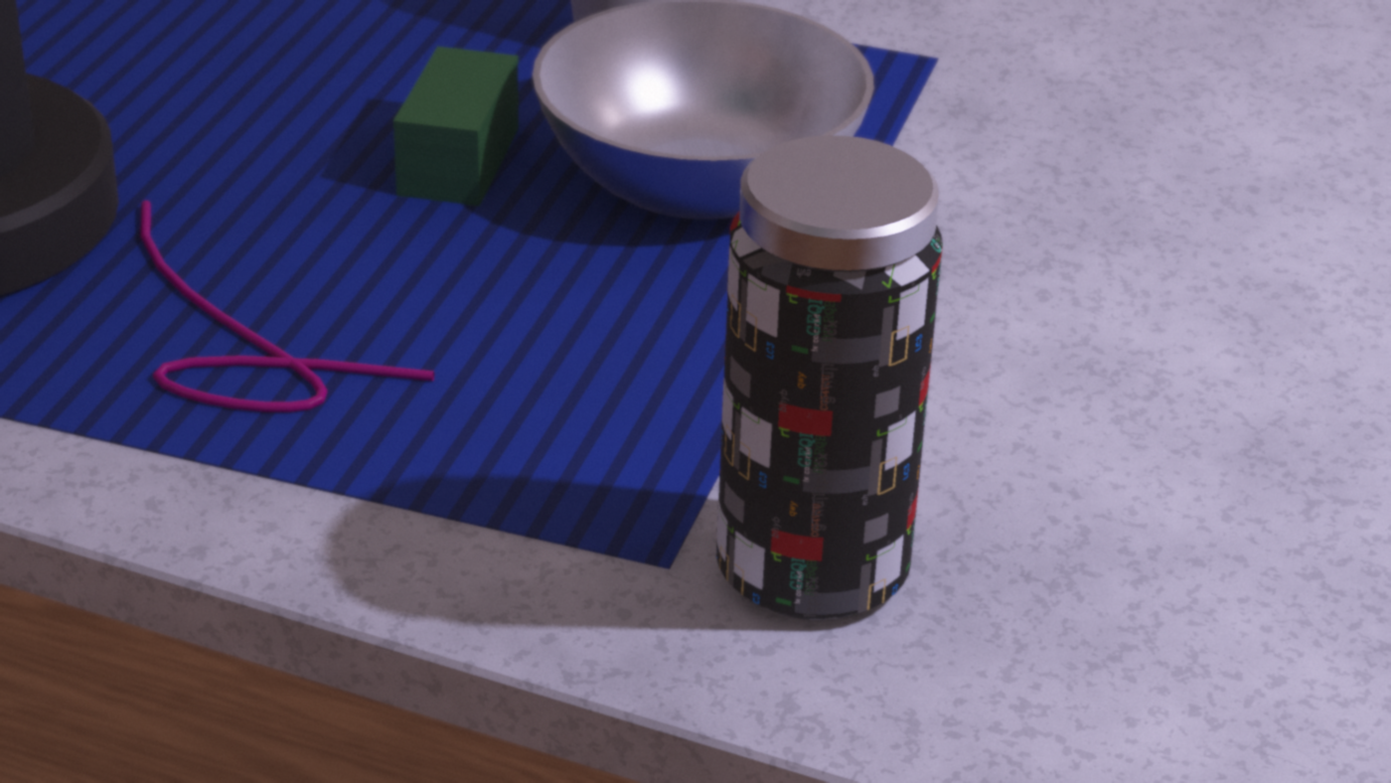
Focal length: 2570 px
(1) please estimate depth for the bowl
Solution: ~44.2 inches
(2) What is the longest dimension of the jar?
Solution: ~6.3 inches
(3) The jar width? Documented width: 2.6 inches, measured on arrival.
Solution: 2.6 inches
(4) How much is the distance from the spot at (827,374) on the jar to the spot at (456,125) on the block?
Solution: ~12.4 inches
